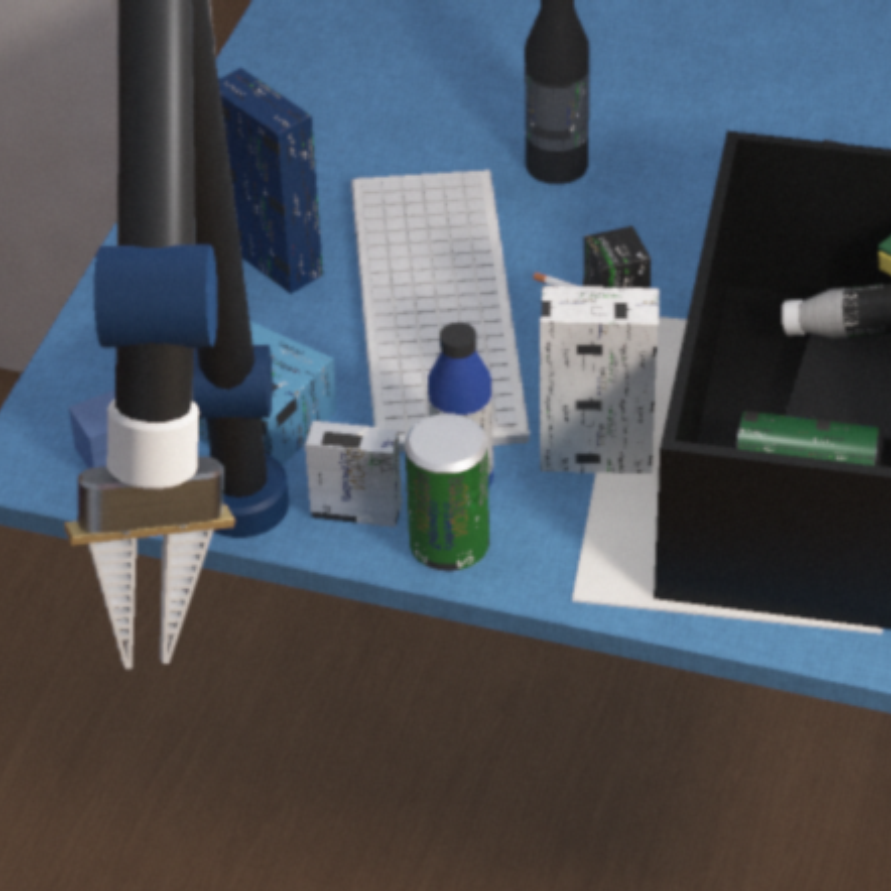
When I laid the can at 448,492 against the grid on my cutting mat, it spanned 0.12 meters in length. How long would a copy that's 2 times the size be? 0.24 meters
